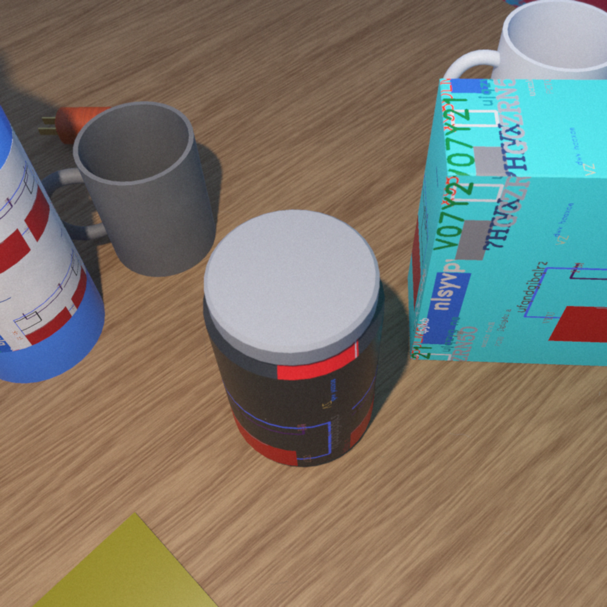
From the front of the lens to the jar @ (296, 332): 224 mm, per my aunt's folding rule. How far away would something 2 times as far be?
448 mm
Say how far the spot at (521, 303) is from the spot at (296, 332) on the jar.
~120 mm
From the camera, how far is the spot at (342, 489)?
~304 mm
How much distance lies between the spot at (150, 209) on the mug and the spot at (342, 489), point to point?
~166 mm
